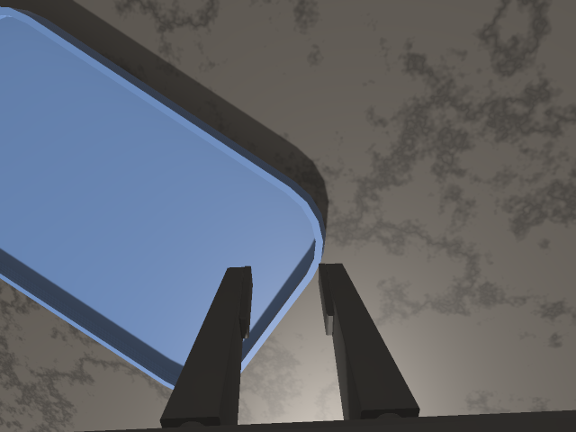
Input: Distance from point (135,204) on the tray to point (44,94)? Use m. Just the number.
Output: 0.071
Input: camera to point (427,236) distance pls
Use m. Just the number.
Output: 0.184
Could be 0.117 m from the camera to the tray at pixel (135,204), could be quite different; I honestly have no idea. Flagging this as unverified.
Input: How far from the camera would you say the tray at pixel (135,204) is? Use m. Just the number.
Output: 0.21
